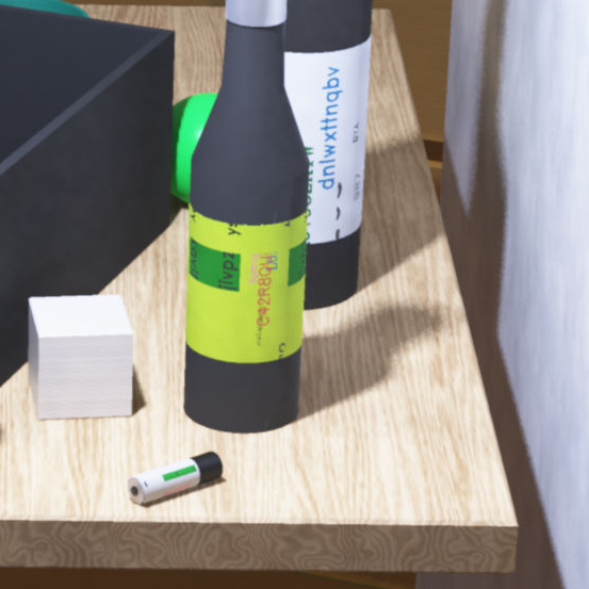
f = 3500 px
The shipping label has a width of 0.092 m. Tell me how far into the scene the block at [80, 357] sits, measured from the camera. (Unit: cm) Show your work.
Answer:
Real span ≈ 5.3 cm
Endpoints: (29, 357), (132, 357)
Span in pixels = 132 − 29 = 103 px
Distance from the camera = focal length × real span / span in pixels = 3500 × 5.3 / 103 = 180.1 cm
